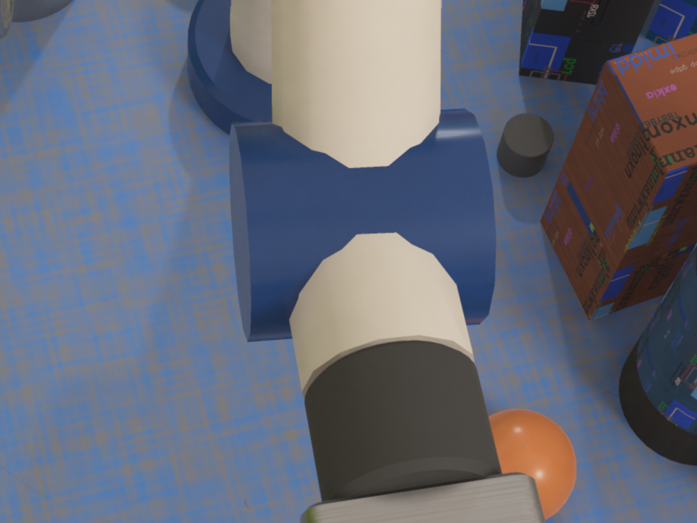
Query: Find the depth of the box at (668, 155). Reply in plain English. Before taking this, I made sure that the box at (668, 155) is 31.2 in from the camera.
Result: I'll go with the given 31.2 in.
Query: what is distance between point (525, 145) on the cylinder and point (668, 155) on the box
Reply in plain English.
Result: It comes to 6.6 in.
